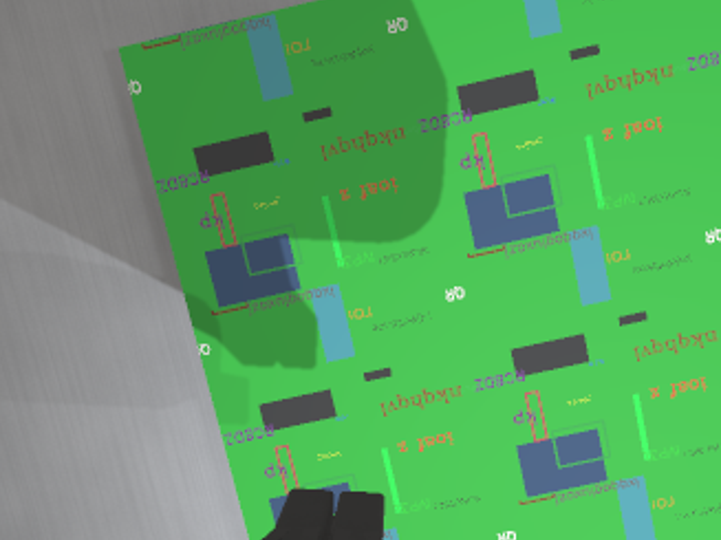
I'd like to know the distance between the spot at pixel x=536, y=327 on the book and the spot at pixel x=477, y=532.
6.2 cm
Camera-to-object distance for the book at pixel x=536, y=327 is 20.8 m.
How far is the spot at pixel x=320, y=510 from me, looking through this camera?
13.4 cm
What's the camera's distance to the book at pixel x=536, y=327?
20.8 m can't be right. It looks like about 20.8 cm.
